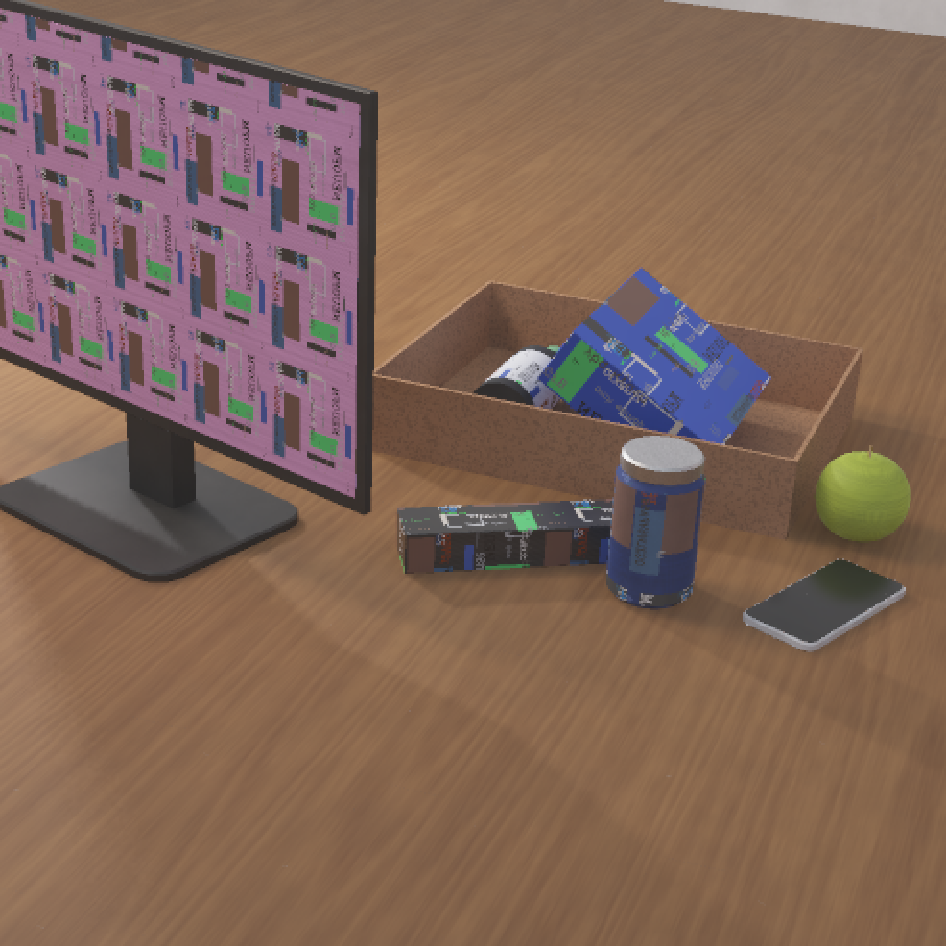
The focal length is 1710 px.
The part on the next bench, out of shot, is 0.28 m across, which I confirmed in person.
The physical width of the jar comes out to 0.07 m.
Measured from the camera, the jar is 1.32 m away.
